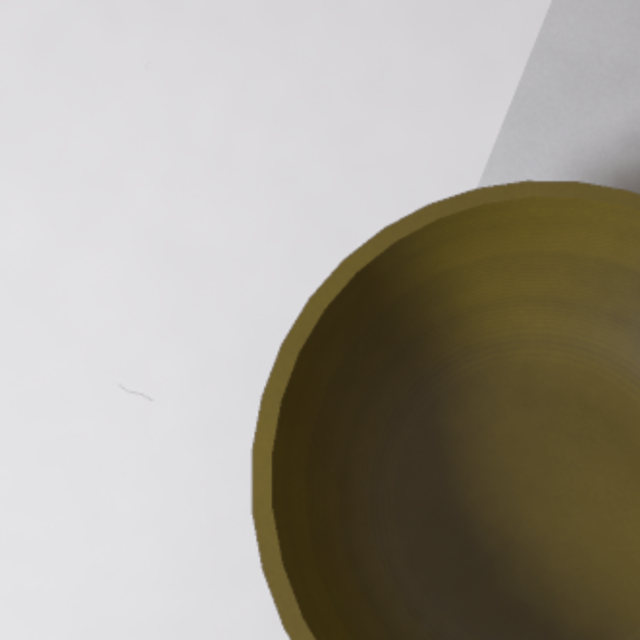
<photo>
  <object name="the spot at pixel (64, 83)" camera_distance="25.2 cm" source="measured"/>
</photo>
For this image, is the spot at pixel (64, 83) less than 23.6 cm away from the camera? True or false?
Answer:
False.
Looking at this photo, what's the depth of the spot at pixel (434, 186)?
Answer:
The depth is 24.8 cm.
